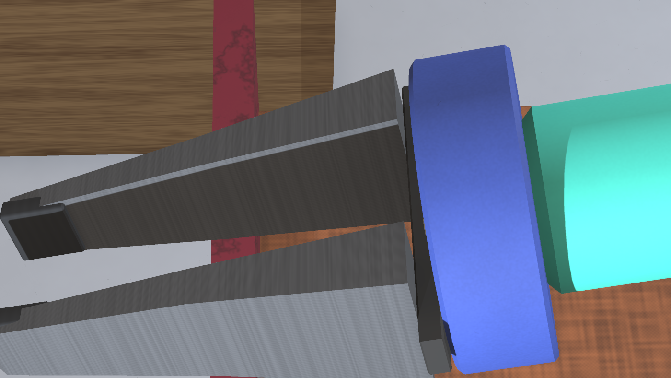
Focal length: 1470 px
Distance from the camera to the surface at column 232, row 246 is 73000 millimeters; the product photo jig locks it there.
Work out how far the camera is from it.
About 679 millimeters, going by the photo. Is 73000 millimeters a typo?
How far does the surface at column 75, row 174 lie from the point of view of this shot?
~1794 millimeters.
